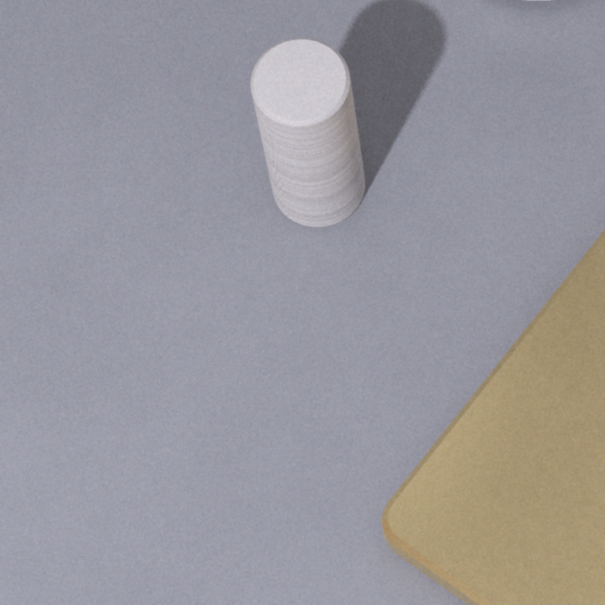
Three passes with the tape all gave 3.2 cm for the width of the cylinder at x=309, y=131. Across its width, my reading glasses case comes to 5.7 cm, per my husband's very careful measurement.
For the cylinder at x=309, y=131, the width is 3.2 cm.
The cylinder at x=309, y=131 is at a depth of 97.7 cm.
